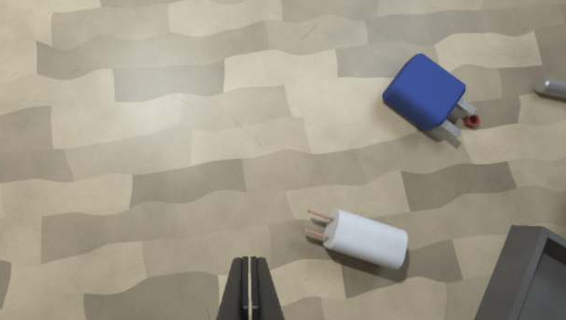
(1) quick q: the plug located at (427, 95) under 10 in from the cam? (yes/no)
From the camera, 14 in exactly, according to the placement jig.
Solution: No.
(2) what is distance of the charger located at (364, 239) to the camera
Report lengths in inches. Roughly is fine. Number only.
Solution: 13
